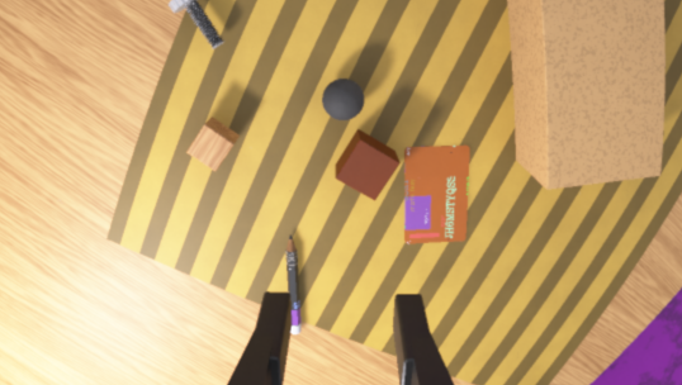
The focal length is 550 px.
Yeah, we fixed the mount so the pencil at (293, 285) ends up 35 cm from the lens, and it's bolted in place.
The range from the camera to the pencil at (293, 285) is 35 cm.
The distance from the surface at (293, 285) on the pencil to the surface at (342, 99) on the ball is 12.9 cm.
